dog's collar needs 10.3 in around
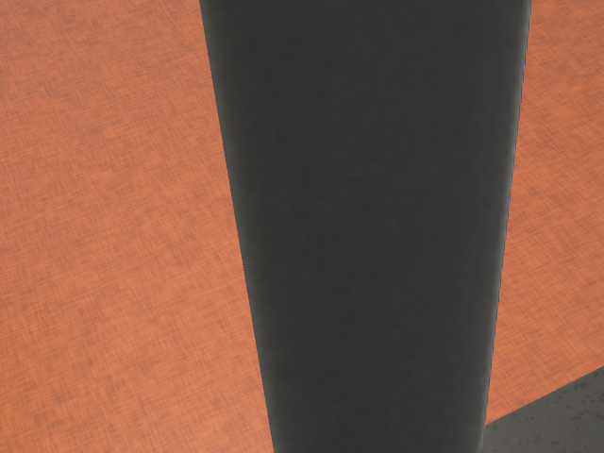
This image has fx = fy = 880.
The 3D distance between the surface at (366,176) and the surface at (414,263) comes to 1.3 in.
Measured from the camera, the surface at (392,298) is 9.3 in away.
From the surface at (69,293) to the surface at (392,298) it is 59.1 in.
